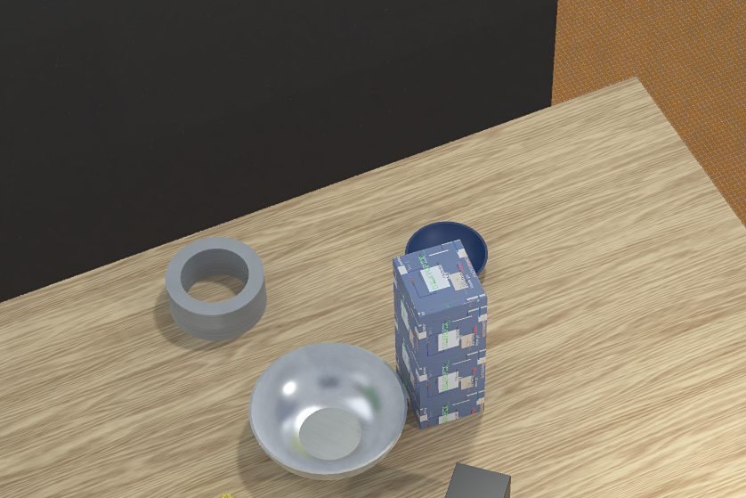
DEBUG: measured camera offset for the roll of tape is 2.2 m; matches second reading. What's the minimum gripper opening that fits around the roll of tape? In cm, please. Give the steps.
Depth = 220.0 cm (from the question)
Edges: (167, 294), (265, 282)
Apparent size = sqrt((265 - 167)^2 + (294 - 282)^2) = 99 px
Focal length ≈ 2030 px
Real size = depth * apparent size / focal length = 220.0 * 99 / 2030 = 10.7 cm
